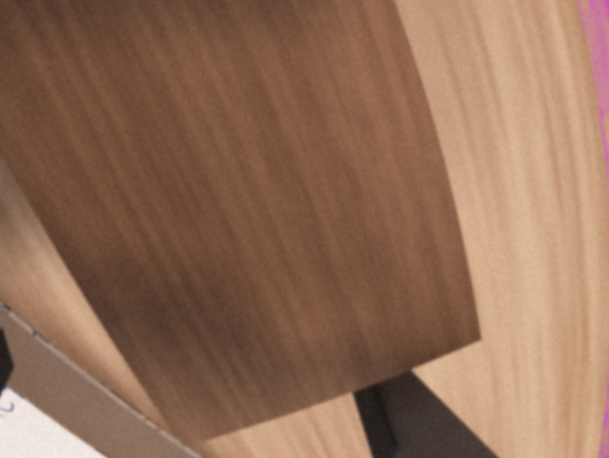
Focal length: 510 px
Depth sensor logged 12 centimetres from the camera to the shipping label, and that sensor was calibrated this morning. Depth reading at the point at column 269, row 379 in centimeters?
~7 centimetres
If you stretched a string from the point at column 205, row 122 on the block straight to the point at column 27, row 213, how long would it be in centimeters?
~8 centimetres
